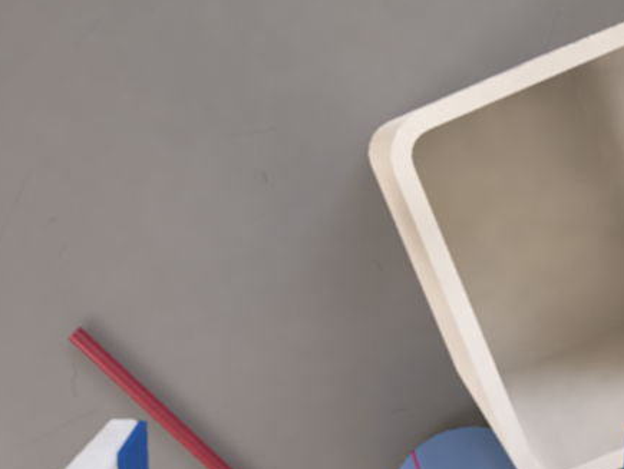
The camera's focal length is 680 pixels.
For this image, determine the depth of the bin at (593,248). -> The depth is 21.2 centimetres.
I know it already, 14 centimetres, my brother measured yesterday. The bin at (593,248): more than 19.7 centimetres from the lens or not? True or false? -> false
